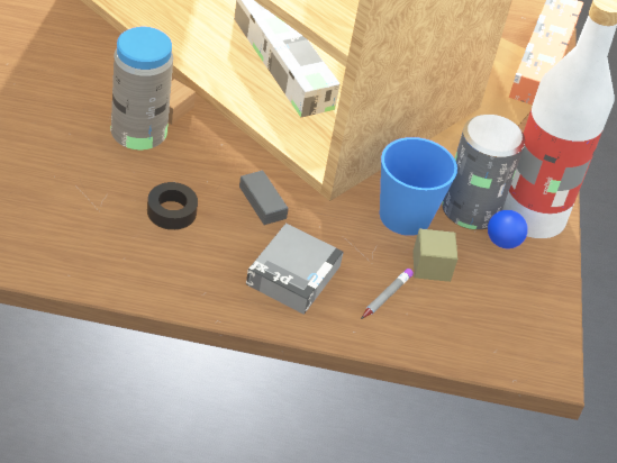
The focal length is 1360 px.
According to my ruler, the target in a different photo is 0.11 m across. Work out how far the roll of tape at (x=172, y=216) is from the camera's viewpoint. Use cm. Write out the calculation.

Real span ≈ 5.5 cm
Edge pixels: (147, 206), (197, 206)
Span in the image = 197 - 147 = 50 px
Depth = focal length * real span / span in the image = 1360 * 5.5 / 50 = 149.6 cm
